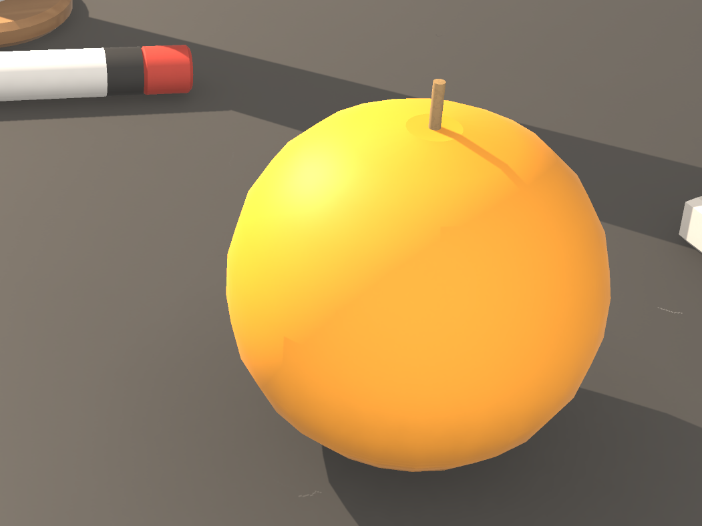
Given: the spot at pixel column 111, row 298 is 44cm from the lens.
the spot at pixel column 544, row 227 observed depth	35.3cm.
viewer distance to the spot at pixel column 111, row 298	44cm.
